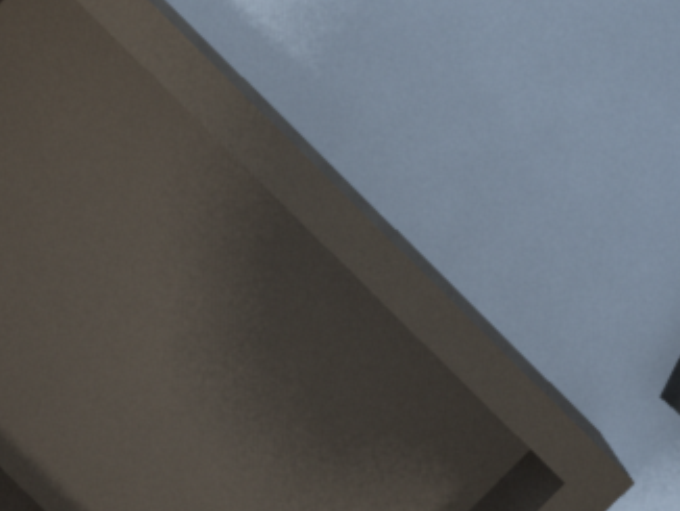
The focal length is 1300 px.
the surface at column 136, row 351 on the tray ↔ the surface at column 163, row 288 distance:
0.01 meters
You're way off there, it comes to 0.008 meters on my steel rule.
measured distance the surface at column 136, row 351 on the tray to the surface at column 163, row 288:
0.008 meters
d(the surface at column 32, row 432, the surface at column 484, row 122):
0.064 meters
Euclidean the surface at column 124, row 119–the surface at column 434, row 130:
0.036 meters
